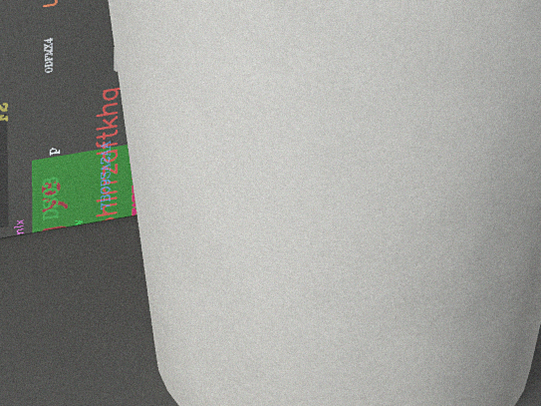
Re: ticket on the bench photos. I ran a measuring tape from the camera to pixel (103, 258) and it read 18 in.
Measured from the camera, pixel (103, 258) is 18 in away.
